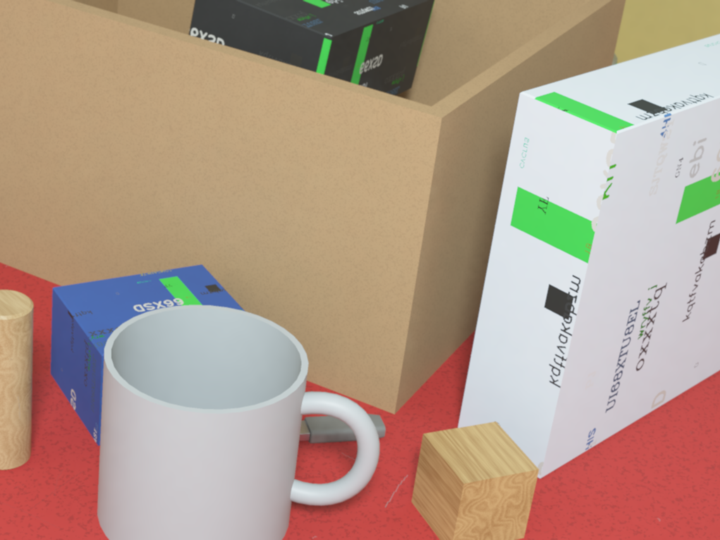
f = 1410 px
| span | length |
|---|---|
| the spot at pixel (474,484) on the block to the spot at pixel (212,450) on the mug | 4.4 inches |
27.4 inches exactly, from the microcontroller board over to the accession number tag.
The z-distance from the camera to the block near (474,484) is 22.4 inches.
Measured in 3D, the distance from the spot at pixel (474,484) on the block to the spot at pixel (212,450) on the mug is 4.4 inches.
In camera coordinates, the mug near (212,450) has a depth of 20.7 inches.
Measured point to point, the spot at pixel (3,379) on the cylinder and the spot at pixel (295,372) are 4.7 inches apart.
